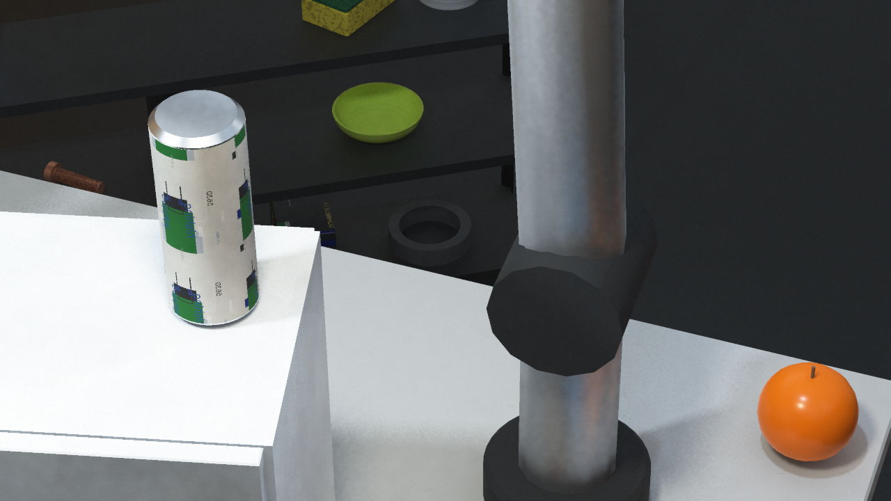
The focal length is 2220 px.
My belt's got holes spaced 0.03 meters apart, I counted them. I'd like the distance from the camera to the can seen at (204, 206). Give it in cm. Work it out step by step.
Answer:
True size ≈ 13.9 cm
Edges: (194, 90), (213, 325)
Size in the image = √((213 − 194)² + (325 − 90)²) = 236 px
Distance from the camera = focal length × true size / size in the image = 2220 × 13.9 / 236 = 130.8 cm
